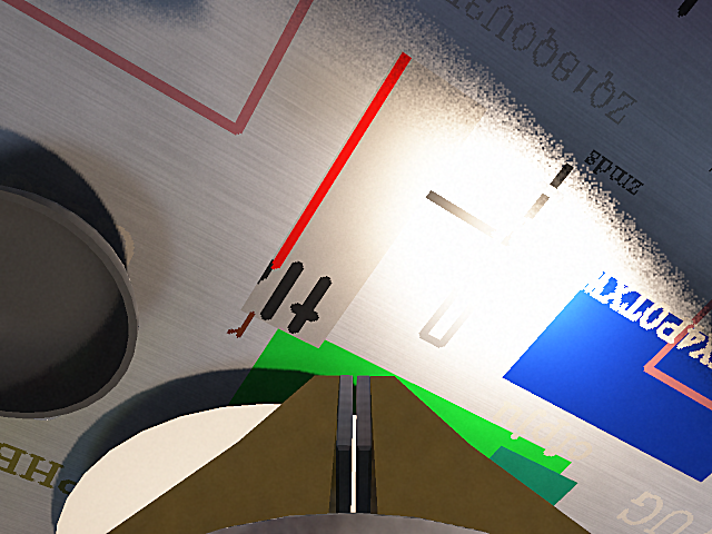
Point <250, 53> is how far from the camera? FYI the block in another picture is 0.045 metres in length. 0.195 metres.
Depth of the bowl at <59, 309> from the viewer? 0.232 metres.
